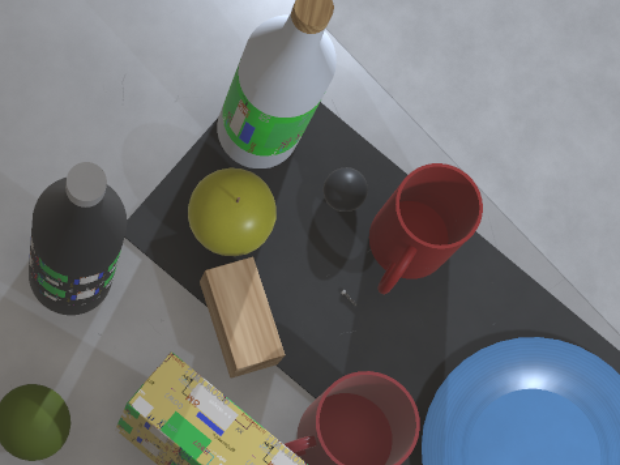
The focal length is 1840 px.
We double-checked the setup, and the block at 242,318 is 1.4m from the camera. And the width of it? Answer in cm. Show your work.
Depth = 140.0 cm (as stated)
Edge pixels: (214, 325), (269, 308)
Apparent size = √((269 - 214)² + (325 - 308)²) = 58 px
True size = depth × apparent size / focal length = 140.0 × 58 / 1840 = 4.4 cm
